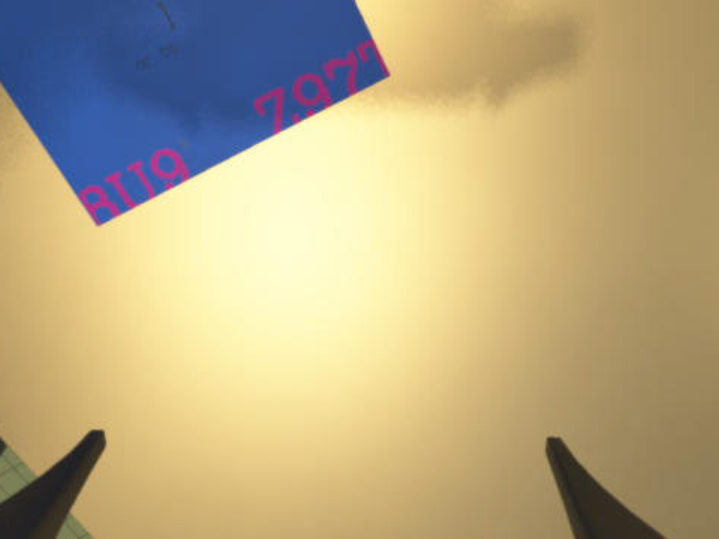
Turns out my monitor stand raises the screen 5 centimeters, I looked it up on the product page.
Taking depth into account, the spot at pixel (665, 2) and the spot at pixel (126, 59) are 19 centimeters apart.
